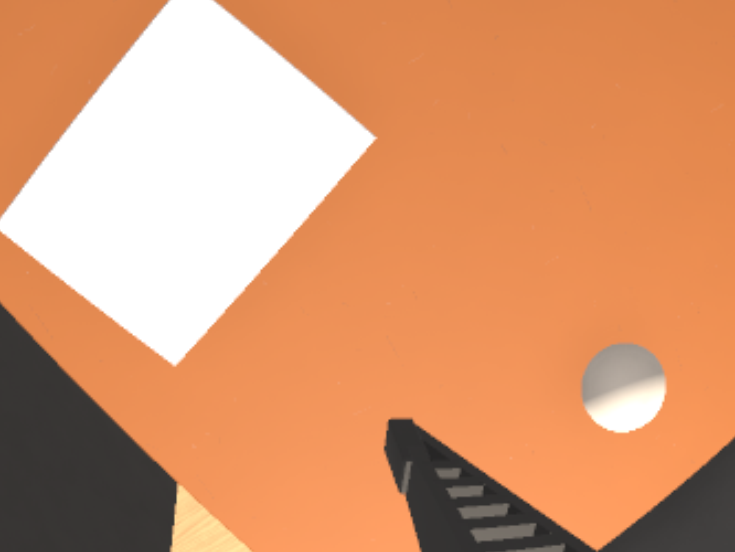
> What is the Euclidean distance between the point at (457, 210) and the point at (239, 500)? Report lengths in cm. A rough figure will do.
Around 27 cm, point to point.
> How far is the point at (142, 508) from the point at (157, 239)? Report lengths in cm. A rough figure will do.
~85 cm
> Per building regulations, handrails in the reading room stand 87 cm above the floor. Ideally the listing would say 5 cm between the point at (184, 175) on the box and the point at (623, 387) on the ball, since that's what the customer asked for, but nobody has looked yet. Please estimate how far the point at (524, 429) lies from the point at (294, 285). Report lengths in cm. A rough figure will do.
Looks like 22 cm.
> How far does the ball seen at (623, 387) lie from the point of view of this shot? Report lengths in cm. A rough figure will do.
51 cm, roughly.
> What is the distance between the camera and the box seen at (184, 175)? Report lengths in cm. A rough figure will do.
Close to 42 cm.
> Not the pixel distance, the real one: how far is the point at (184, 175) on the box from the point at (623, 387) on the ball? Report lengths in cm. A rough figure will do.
My estimate is 34 cm.
